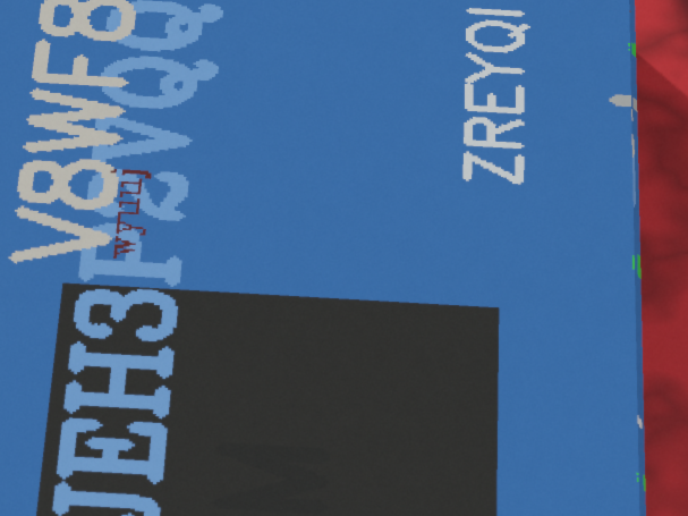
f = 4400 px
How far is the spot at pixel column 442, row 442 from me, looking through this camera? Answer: 49.7 cm or so.
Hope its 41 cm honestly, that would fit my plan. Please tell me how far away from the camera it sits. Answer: Close to 49.7 cm.
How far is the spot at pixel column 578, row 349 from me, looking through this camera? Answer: Depth: 50.8 cm.
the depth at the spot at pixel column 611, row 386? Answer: About 50.4 cm from the camera.
